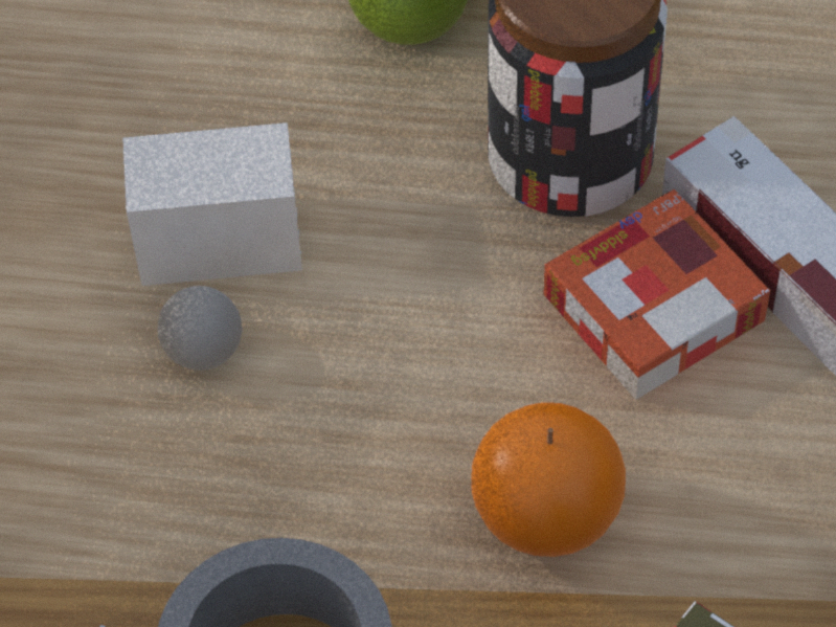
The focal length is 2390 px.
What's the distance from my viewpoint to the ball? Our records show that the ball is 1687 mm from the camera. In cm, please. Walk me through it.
Depth ≈ 168.7 cm (as stated)
There's nothing to calculate: the depth is 168.7 cm.
